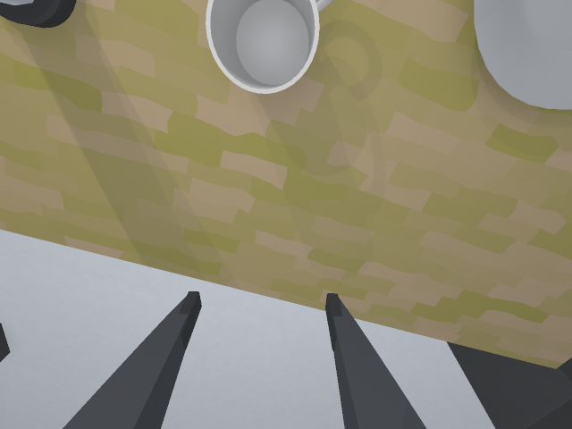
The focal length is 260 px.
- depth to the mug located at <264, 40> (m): 0.246
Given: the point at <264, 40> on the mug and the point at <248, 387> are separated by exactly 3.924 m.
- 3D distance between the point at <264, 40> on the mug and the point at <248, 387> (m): 3.924
